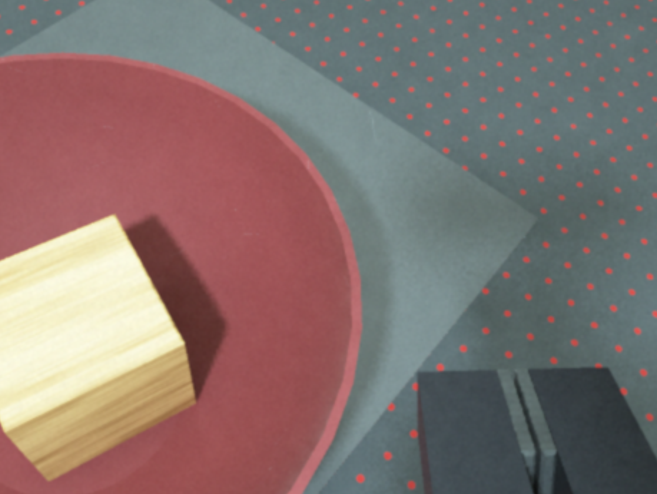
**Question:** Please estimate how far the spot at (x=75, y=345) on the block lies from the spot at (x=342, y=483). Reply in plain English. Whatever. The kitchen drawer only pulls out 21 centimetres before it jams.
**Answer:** Roughly 11.2 centimetres.

